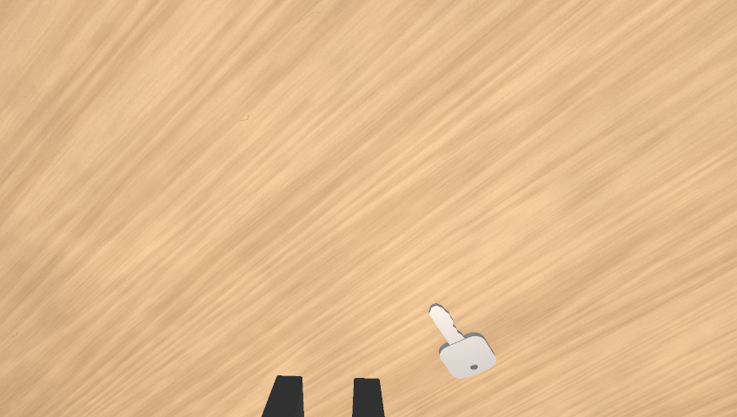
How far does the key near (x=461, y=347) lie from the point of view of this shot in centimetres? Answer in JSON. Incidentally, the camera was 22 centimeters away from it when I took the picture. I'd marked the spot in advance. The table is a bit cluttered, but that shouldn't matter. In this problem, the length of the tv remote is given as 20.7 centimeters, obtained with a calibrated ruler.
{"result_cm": 22}
